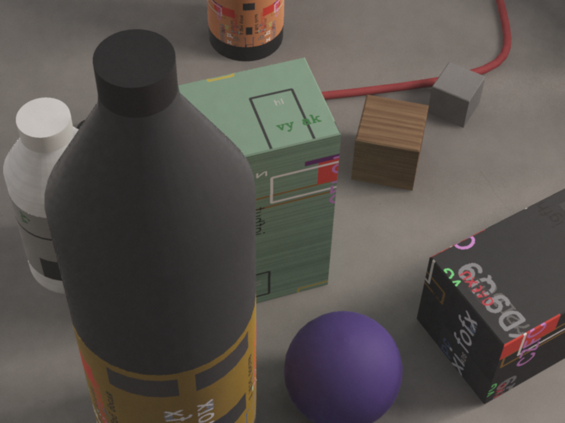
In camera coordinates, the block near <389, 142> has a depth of 74.1cm.
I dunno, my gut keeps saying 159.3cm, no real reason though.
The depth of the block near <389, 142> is 74.1cm.
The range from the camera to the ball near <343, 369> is 61.3cm.
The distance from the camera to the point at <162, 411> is 53.3cm.
